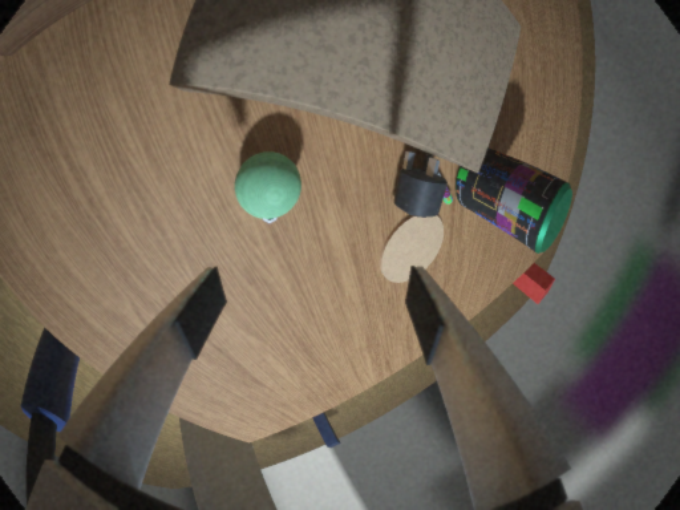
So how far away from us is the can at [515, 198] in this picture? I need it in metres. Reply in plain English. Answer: The depth of the can at [515, 198] is 0.176 m.
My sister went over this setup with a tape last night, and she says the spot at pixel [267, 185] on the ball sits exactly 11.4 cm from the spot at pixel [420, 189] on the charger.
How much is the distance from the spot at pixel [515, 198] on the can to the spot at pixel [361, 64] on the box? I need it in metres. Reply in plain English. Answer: In the real scene, the spot at pixel [515, 198] on the can and the spot at pixel [361, 64] on the box are separated by 0.169 m, point to point.
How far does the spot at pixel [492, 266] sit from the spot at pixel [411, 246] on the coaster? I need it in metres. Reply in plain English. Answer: The straight-line distance between the spot at pixel [411, 246] on the coaster and the spot at pixel [492, 266] is 0.256 m.
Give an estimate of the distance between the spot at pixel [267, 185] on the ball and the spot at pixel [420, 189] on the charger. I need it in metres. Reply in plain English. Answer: The segment joining the spot at pixel [267, 185] on the ball and the spot at pixel [420, 189] on the charger has a length of 0.114 m.
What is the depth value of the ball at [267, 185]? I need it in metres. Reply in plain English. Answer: The camera depth at the ball at [267, 185] is 0.123 m.
